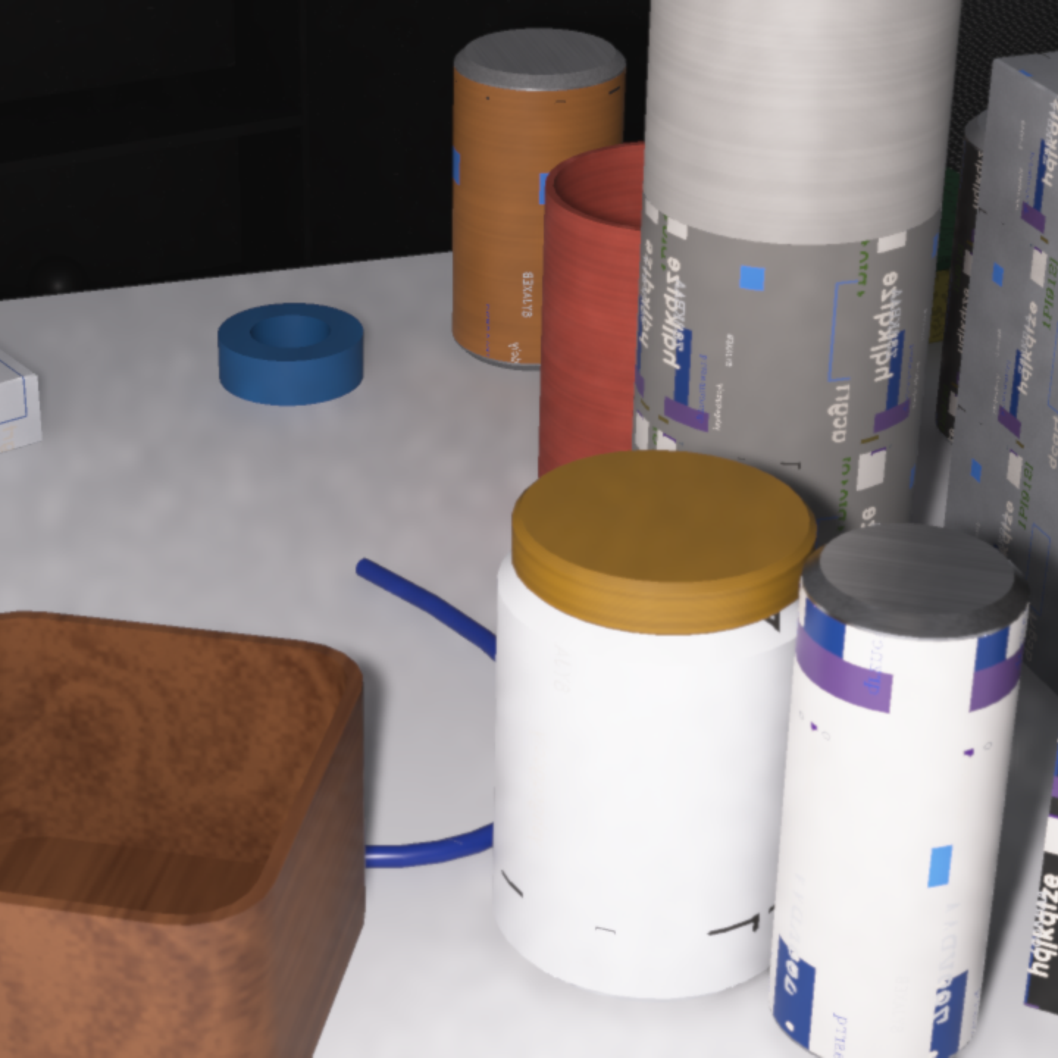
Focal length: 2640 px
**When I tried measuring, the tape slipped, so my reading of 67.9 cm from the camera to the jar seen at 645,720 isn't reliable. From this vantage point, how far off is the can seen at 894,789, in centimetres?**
62.2

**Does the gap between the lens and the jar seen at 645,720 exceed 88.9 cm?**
Nope.

